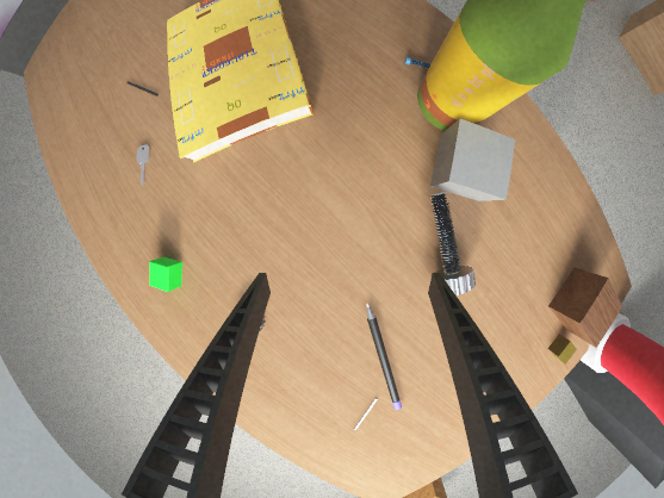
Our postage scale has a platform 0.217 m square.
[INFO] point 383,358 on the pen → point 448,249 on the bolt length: 0.121 m
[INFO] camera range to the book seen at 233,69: 0.202 m
